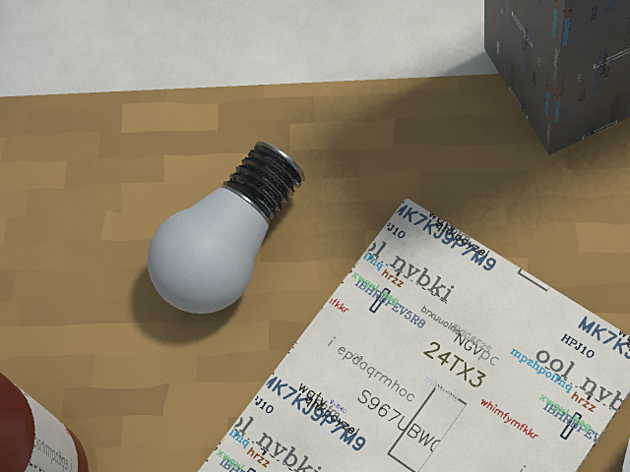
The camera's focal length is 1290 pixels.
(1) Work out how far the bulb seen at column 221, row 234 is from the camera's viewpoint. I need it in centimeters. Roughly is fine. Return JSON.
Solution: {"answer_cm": 50}
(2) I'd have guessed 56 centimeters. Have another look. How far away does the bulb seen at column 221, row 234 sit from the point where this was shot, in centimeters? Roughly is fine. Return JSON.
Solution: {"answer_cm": 50}
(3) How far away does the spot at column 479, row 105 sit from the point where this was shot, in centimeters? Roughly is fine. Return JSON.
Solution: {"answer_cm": 55}
